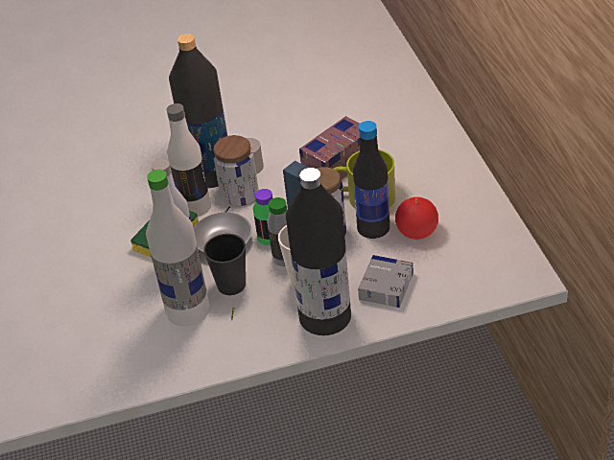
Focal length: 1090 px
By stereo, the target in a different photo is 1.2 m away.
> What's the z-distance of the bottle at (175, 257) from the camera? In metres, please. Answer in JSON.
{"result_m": 1.74}
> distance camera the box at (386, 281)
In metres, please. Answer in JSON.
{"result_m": 1.84}
